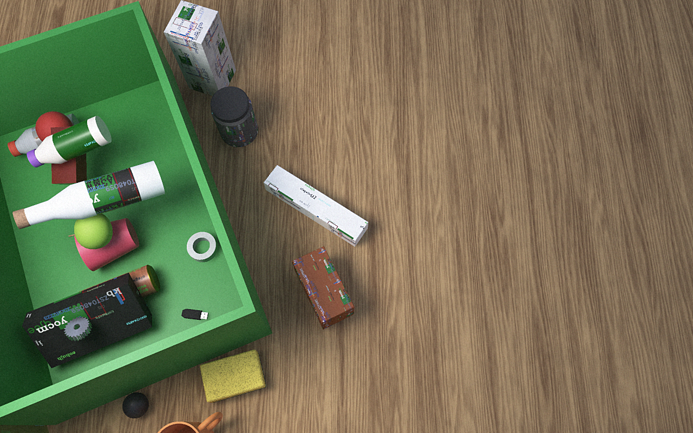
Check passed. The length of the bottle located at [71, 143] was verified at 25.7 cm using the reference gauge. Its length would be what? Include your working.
Real span = 25.7 cm, as given
Answer: 25.7 cm
